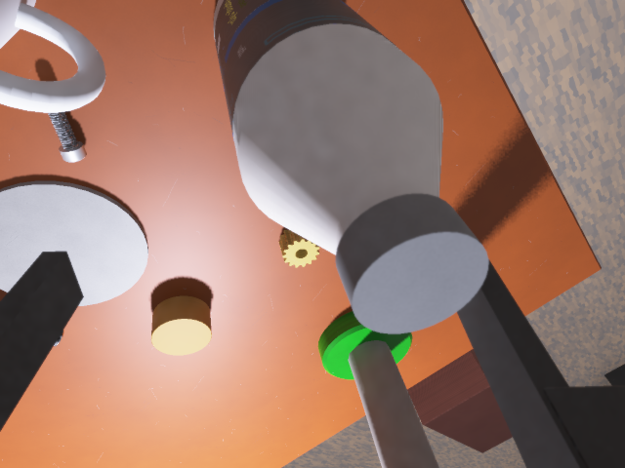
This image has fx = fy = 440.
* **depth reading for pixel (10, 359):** 9.3 cm.
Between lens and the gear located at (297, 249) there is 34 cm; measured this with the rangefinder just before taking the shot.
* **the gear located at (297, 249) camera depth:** 34 cm.
